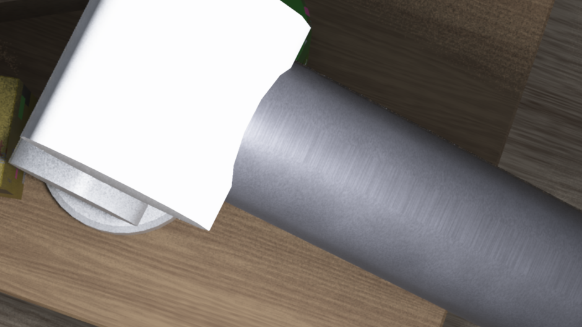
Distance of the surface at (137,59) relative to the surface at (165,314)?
628 mm
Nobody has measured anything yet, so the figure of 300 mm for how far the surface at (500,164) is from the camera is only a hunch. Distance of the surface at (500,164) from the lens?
2124 mm
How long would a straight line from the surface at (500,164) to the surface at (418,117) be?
662 mm
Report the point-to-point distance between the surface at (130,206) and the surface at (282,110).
407 mm
